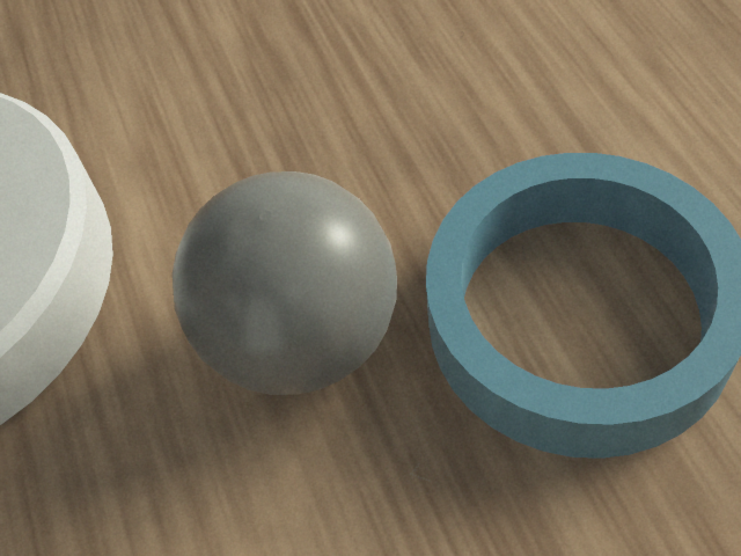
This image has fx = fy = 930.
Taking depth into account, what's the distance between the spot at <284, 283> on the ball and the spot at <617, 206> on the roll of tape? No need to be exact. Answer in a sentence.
Between the spot at <284, 283> on the ball and the spot at <617, 206> on the roll of tape, the distance is 13 centimeters.
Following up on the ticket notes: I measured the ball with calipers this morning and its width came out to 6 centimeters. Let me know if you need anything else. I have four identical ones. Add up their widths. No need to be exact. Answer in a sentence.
That comes to 24 centimeters.
